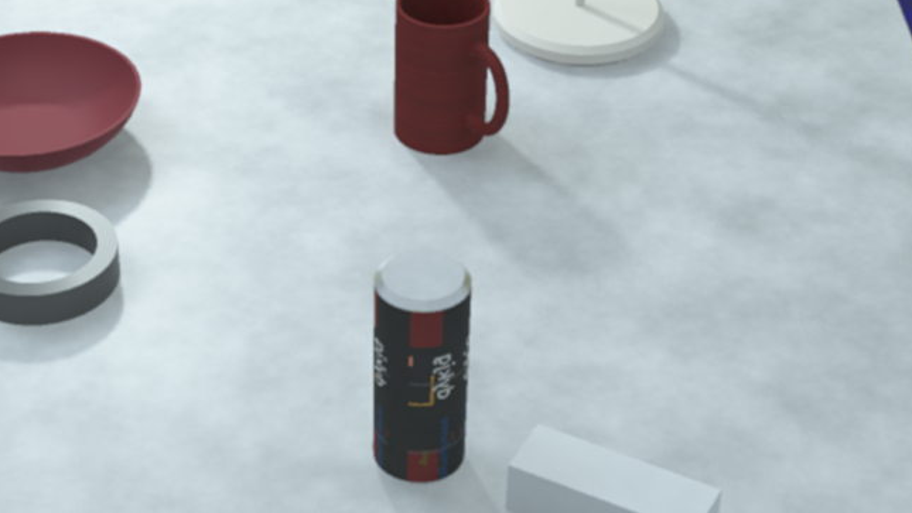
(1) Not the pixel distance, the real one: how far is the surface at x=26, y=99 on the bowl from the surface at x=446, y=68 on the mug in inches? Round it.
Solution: About 12 inches.
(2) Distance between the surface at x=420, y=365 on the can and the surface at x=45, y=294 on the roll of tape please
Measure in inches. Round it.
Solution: About 11 inches.
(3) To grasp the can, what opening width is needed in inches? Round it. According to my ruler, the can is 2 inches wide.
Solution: 2 inches.
